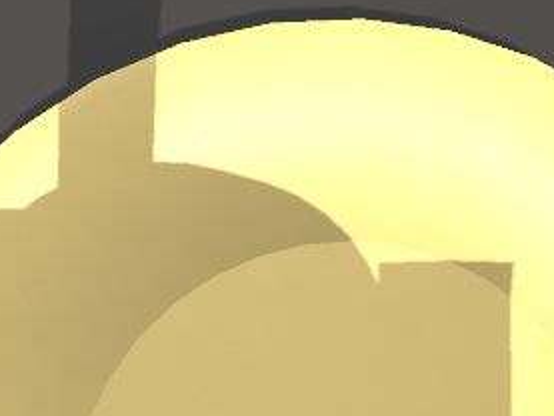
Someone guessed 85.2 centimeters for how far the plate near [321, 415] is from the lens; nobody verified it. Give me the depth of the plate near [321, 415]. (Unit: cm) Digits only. 18.7
